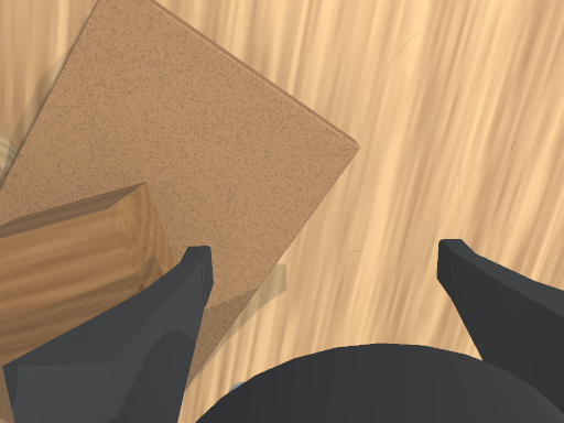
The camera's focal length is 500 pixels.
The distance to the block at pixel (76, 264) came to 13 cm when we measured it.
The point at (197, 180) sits 15.6 cm from the camera.
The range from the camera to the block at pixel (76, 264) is 13 cm.
